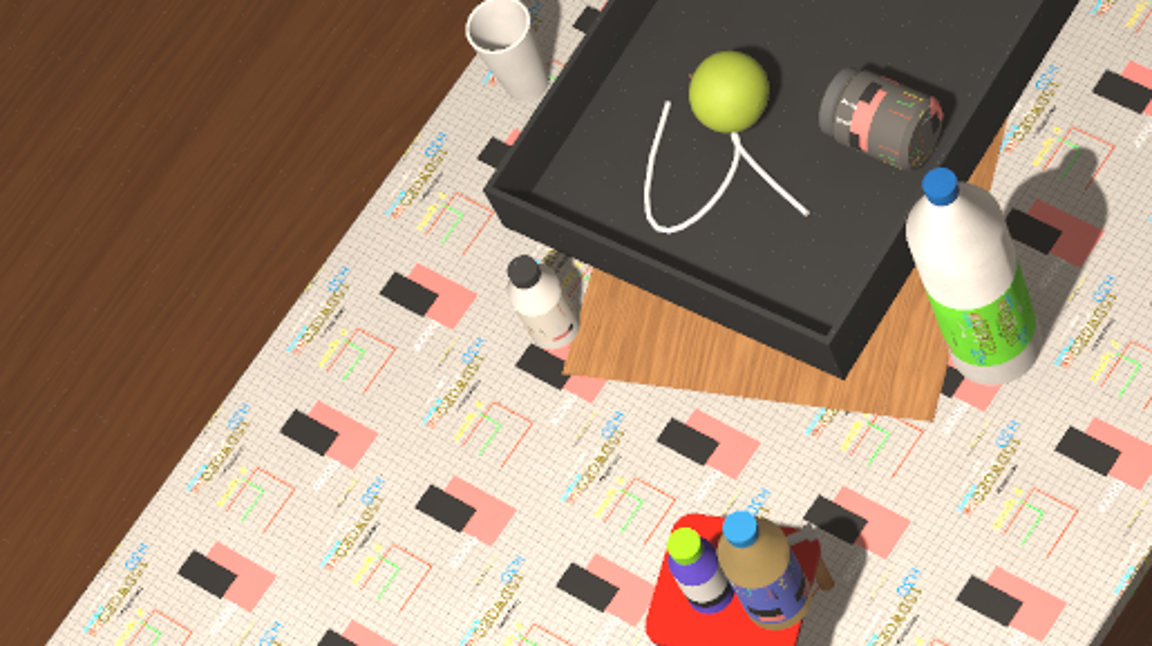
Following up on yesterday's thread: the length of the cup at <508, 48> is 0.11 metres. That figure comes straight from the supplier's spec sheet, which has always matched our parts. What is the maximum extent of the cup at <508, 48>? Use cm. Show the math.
Real size = 11.0 cm, as given
There's nothing to calculate: the length is 11.0 cm.
